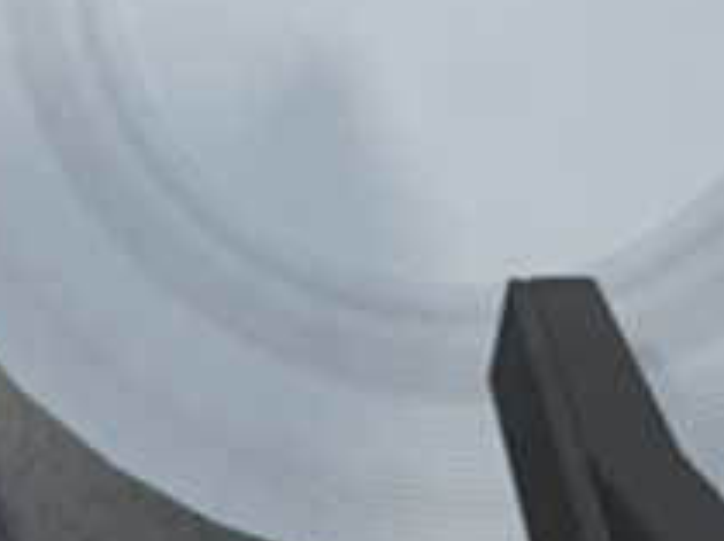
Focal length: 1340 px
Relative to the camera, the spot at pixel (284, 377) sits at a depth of 18.5 cm.
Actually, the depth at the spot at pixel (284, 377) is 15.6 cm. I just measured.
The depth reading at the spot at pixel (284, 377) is 15.6 cm.
